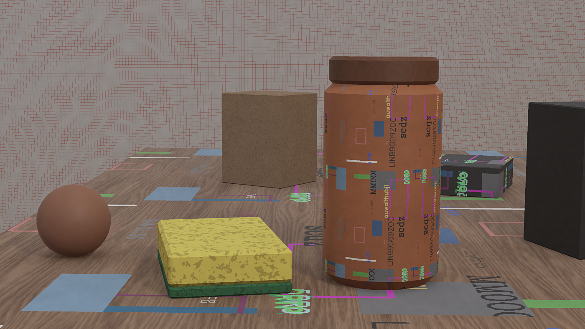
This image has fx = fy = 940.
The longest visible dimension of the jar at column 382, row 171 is 127 millimetres.
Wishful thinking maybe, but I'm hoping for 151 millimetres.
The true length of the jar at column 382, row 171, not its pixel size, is 127 millimetres.
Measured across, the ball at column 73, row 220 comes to 45 millimetres.
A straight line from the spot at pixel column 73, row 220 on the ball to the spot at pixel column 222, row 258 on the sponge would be 121 millimetres long.
